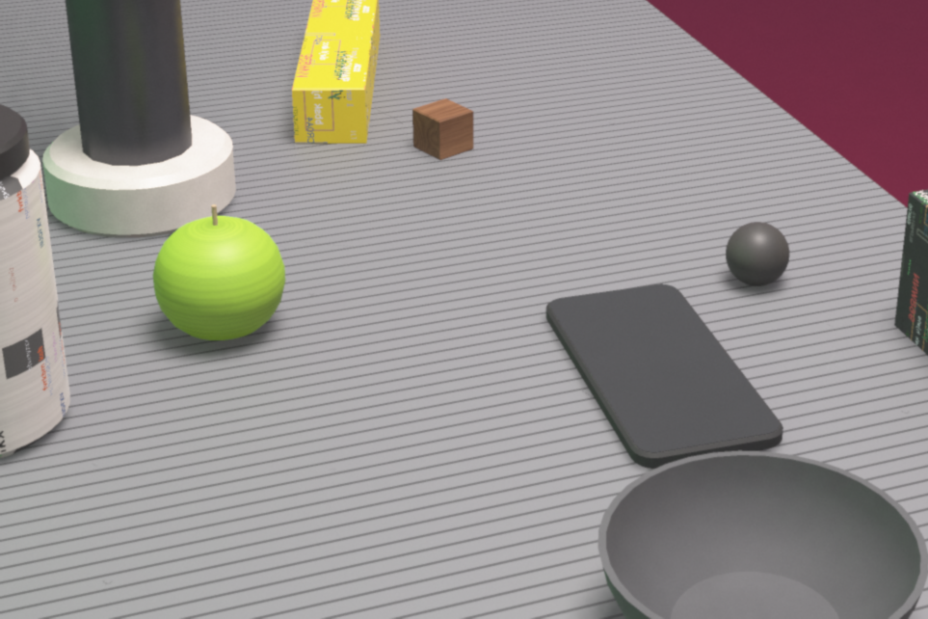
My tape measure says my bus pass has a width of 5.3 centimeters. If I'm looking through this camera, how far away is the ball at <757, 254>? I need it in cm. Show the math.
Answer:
Actual span ≈ 3.3 cm
Opposite edges: (735, 231), (780, 276)
Span in pixels = √((780 − 735)² + (276 − 231)²) = 64 px
Focal length ≈ 1740 px
Depth = focal length × actual span ÷ span in pixels = 1740 × 3.3 ÷ 64 = 89.7 cm
